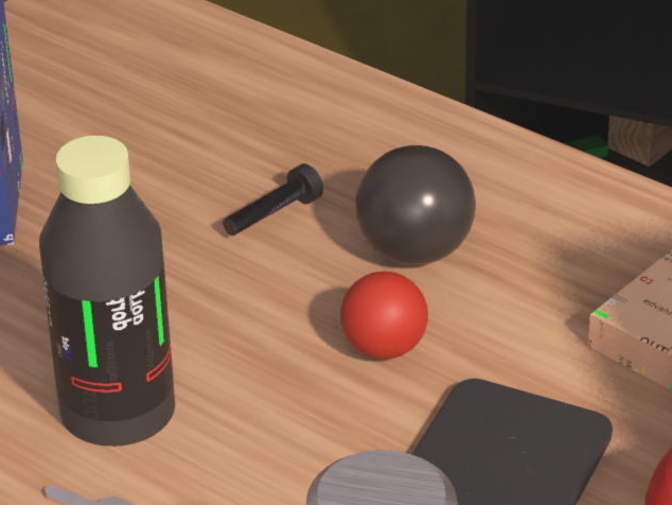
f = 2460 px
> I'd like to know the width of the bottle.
Approximately 5.1 cm.
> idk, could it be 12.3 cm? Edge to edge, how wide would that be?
About 5.1 cm across.
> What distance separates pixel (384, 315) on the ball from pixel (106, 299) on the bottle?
Straight line: 13.6 cm.
